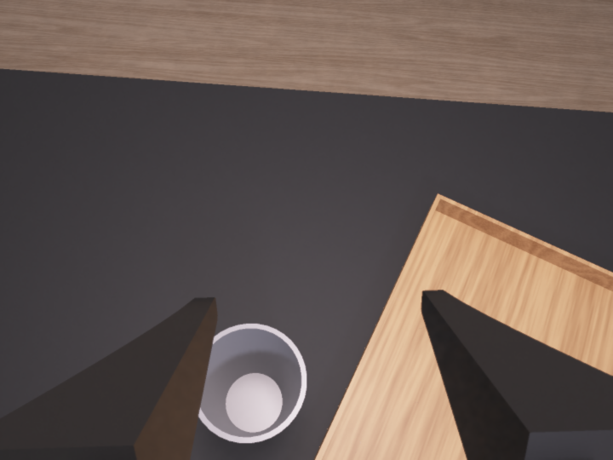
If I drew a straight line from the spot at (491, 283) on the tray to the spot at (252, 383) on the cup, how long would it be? 9 inches
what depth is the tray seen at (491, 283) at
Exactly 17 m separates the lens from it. It looks closer to 17 inches, so I'd double-check that 17 m.
